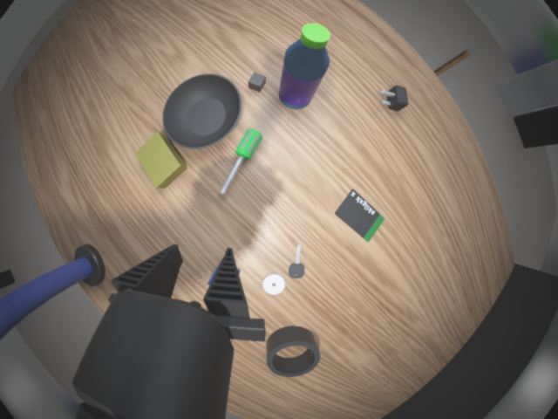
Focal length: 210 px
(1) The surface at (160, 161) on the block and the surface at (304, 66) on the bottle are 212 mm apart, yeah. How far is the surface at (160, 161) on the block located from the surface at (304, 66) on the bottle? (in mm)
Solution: 212 mm
